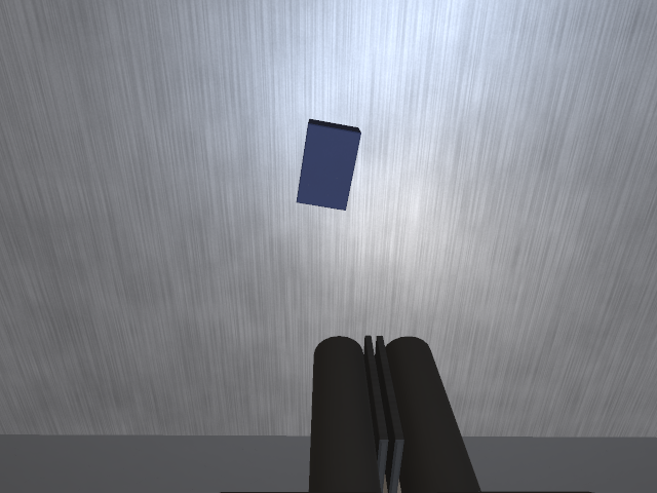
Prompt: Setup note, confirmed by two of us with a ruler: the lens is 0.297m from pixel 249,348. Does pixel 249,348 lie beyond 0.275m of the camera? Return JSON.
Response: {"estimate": true}

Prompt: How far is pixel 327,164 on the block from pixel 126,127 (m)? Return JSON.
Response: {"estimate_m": 0.12}

